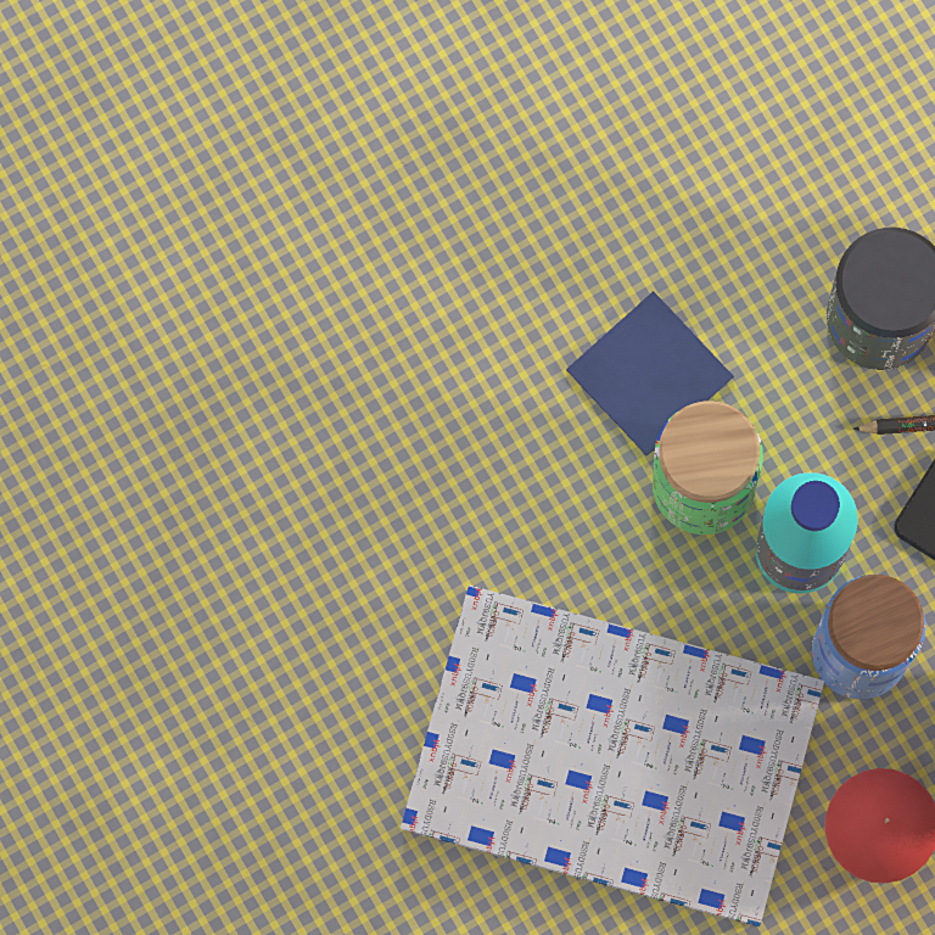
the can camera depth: 2.36 m.
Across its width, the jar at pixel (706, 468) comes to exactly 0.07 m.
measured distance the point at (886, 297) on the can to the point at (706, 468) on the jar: 0.17 m.
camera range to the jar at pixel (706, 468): 2.43 m.
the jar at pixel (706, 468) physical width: 0.07 m.
